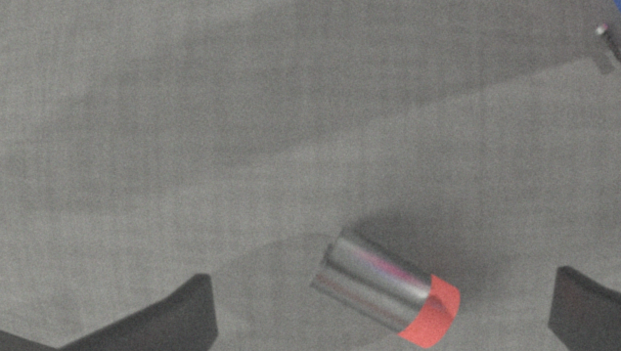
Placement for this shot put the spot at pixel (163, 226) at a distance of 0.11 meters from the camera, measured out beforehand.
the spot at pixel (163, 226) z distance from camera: 0.11 meters
